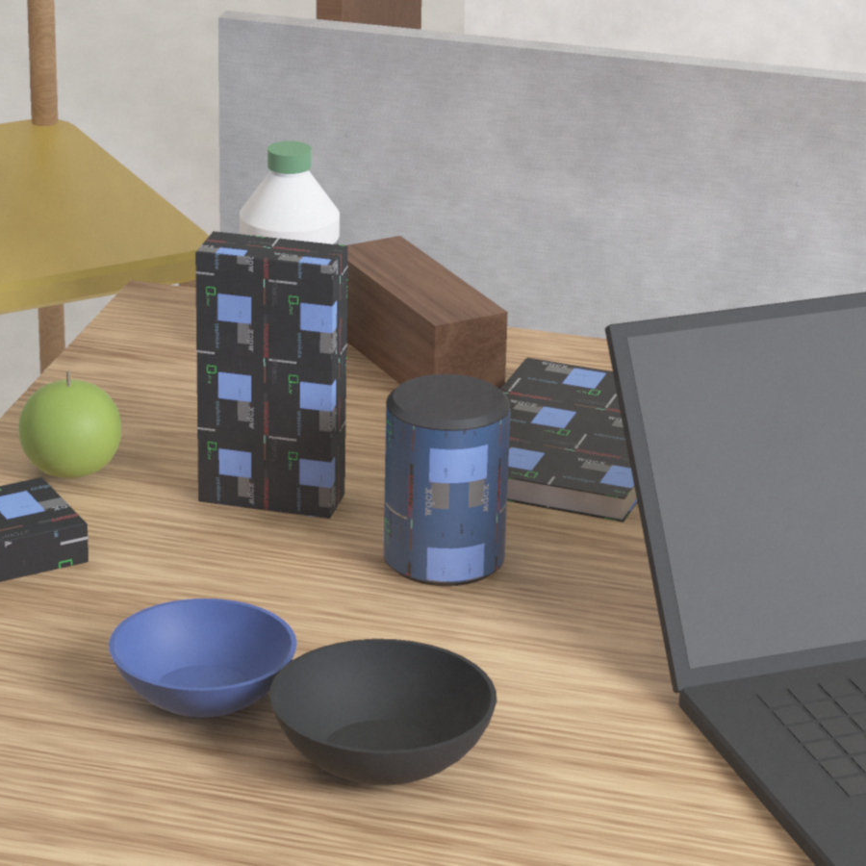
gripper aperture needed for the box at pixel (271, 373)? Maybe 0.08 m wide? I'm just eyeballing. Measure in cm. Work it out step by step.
Distance from the camera ≈ 186.9 cm
Edge pixels: (198, 373), (346, 375)
Span in pixels = sqrt((346 - 198)^2 + (375 - 373)^2) = 148 px
Focal length ≈ 3020 px
Real span = distance from the camera * span in pixels / focal length = 186.9 * 148 / 3020 = 9.2 cm
